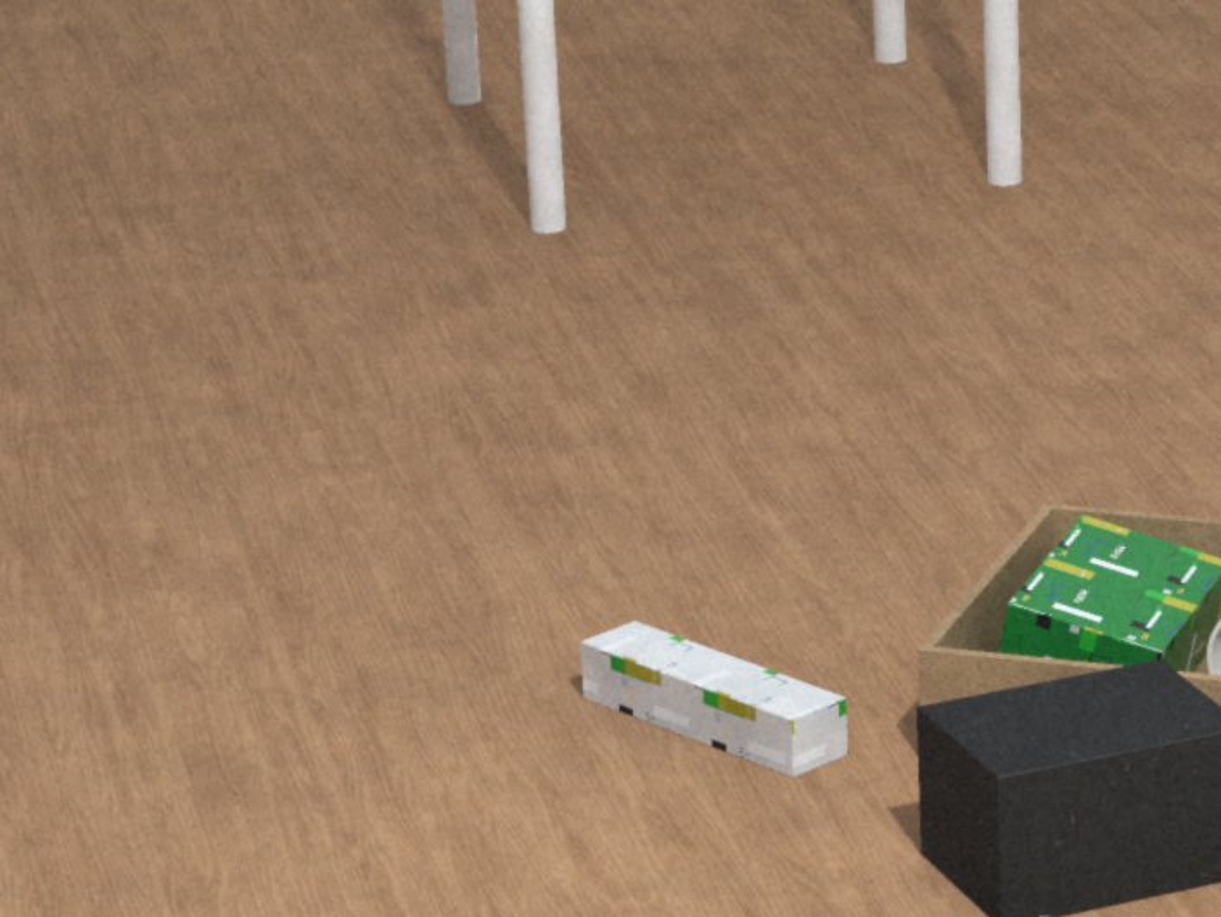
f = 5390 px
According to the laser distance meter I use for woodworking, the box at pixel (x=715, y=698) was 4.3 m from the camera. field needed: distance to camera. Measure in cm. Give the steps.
Distance from the camera = 430.0 cm (from the question)
There's nothing to calculate: the depth is 430.0 cm.
